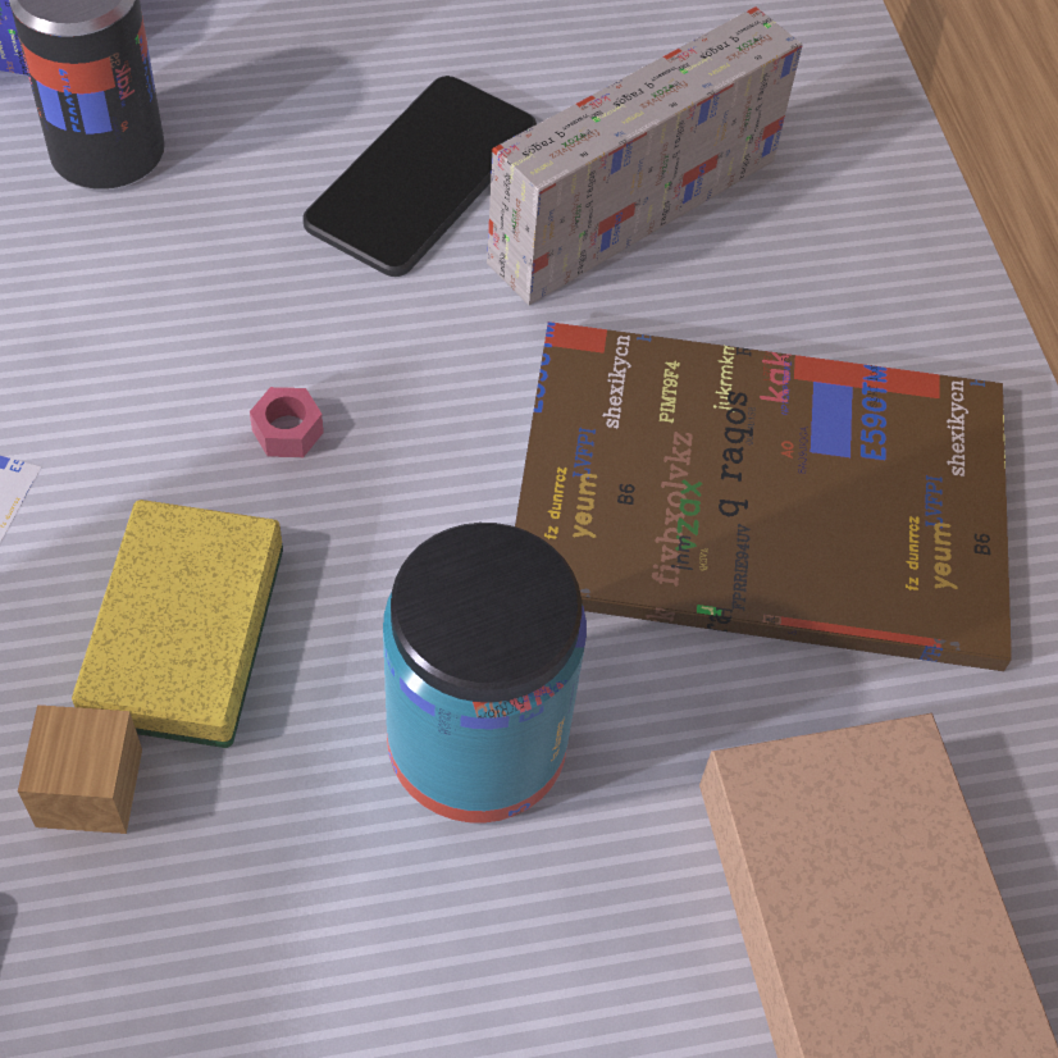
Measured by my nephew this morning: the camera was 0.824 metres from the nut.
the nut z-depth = 0.824 metres
